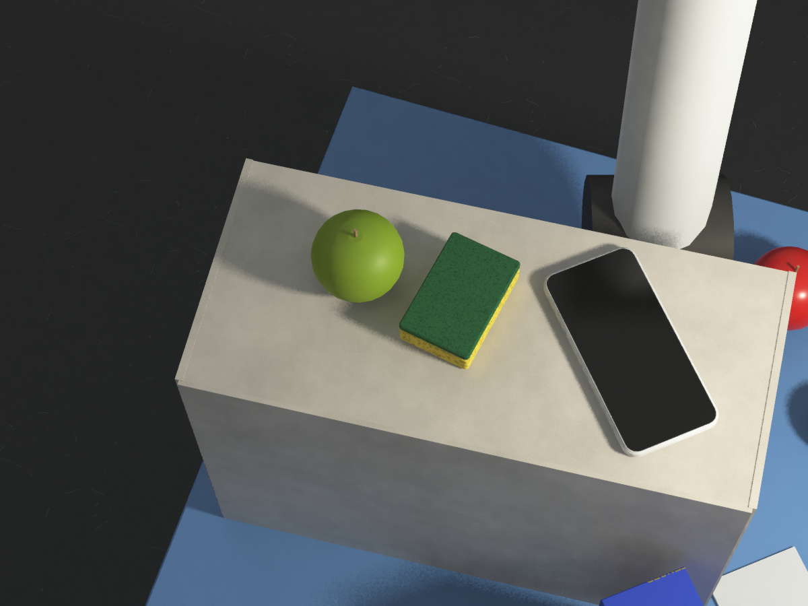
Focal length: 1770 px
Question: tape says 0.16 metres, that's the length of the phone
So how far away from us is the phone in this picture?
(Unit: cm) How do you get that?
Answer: Actual size ≈ 16.0 cm (from the question)
Opposite edges: (585, 260), (676, 441)
Apparent size = sqrt((676 - 585)^2 + (441 - 260)^2) = 203 px
Depth = focal length * actual size / apparent size = 1770 * 16.0 / 203 = 139.5 cm
